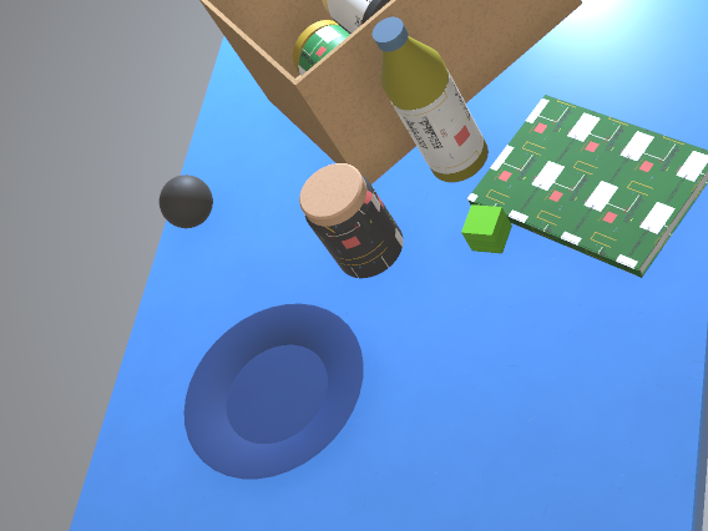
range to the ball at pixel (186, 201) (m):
1.5
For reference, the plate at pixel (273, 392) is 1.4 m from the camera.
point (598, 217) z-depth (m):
1.3
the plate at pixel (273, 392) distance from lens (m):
1.4
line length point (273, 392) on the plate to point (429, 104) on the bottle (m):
0.3
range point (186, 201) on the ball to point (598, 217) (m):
0.4
